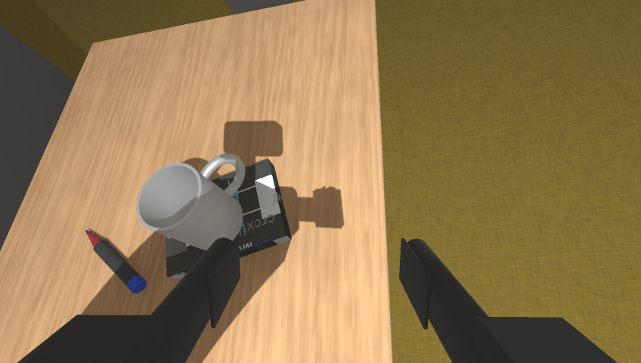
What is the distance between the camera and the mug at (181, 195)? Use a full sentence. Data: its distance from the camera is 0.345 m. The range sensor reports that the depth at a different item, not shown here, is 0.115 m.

The mug at (181, 195) has a depth from the camera of 0.345 m.

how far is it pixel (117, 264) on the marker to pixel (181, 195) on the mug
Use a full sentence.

In the real scene, pixel (117, 264) on the marker and pixel (181, 195) on the mug are separated by 0.128 m, point to point.

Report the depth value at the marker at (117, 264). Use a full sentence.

Relative to the camera, the marker at (117, 264) sits at a depth of 0.379 m.

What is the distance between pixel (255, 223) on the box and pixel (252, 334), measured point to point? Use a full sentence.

The Euclidean distance from pixel (255, 223) on the box to pixel (252, 334) measures 0.114 m.

